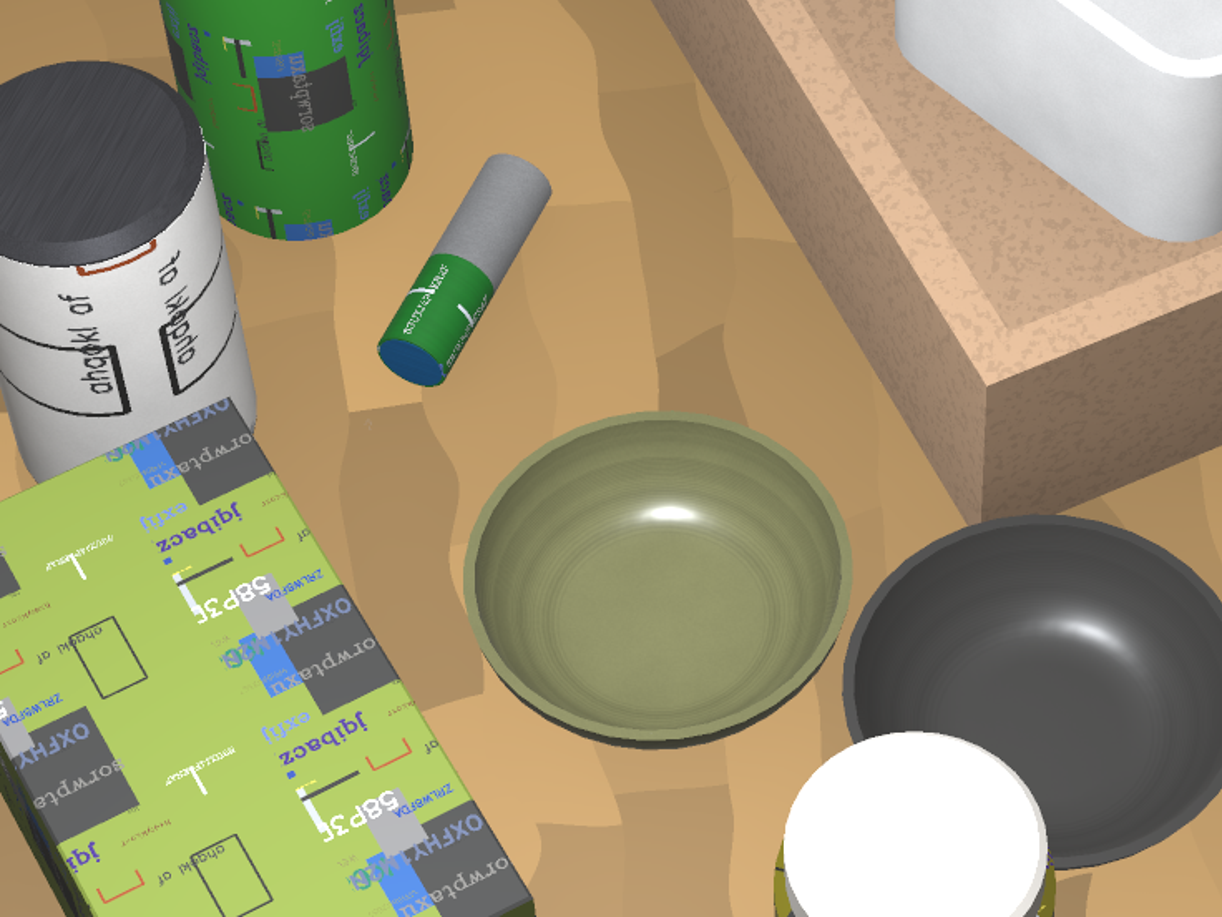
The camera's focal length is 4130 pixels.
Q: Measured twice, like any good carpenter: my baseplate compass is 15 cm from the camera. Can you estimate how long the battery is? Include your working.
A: Distance ~ 115.5 cm
Opposite edges: (402, 376), (528, 163)
Span in the image = sqrt((528 - 402)**2 + (376 - 163)**2) = 247 px
Physical span = distance * span in the image / focal length = 115.5 * 247 / 4130 = 6.9 cm
